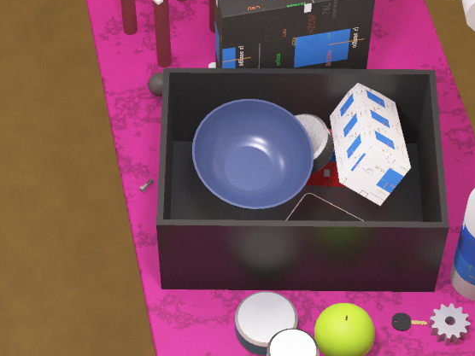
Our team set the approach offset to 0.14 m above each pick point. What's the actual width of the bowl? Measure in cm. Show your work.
Depth ≈ 195.4 cm
Edges: (192, 154), (313, 154)
Size in the image = 313 - 192 = 121 px
Focal length ≈ 1450 px
Physical size = depth · size in the image / focal length = 195.4 · 121 / 1450 = 16.3 cm
